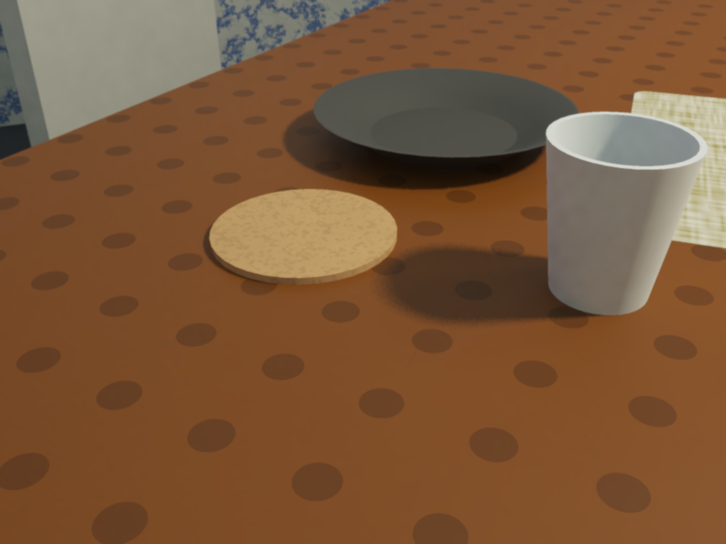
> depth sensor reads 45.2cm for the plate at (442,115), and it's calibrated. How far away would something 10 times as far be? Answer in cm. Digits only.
452
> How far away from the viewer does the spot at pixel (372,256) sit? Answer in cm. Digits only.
31
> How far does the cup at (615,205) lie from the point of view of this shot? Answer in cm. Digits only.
25
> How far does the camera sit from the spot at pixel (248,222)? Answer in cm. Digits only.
33.6
